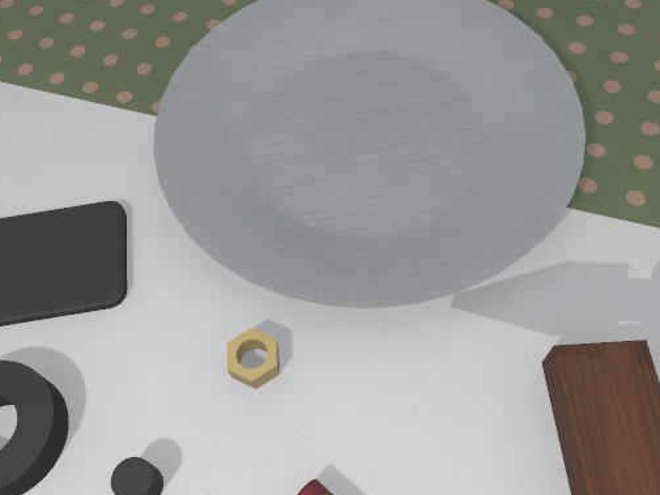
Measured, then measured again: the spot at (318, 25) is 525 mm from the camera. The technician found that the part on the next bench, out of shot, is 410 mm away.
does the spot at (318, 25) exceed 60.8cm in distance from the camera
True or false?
False.
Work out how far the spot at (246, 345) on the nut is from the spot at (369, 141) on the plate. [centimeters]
18cm.
